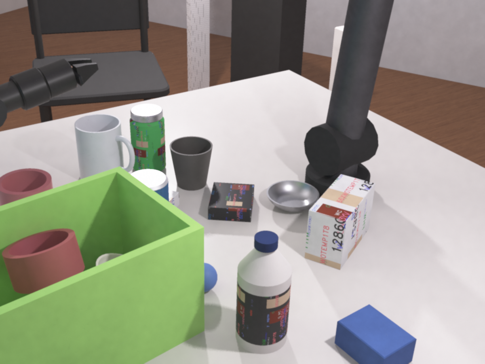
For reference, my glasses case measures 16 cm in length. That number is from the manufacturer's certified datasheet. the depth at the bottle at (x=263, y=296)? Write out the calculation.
Real size ≈ 6.8 cm
Edge pixels: (237, 291), (290, 293)
Apparent size = sqrt((290 - 237)^2 + (293 - 291)^2) = 53 px
Focal length ≈ 650 px
Depth = focal length * real size / apparent size = 650 * 6.8 / 53 = 83.4 cm
